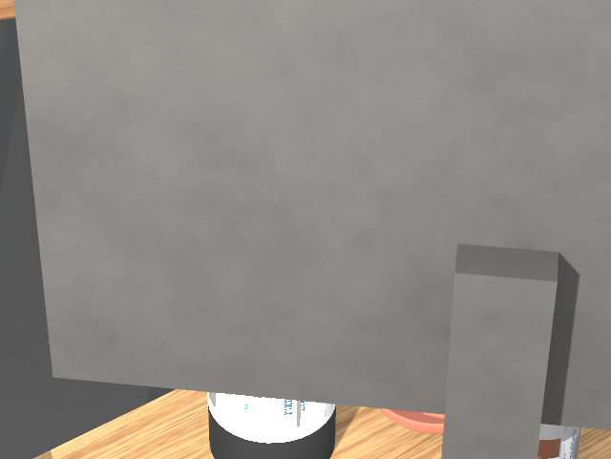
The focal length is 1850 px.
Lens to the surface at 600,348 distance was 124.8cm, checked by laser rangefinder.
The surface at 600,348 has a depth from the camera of 124.8cm.
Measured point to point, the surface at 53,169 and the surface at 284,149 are 15.6cm apart.
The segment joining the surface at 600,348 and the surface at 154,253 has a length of 30.8cm.
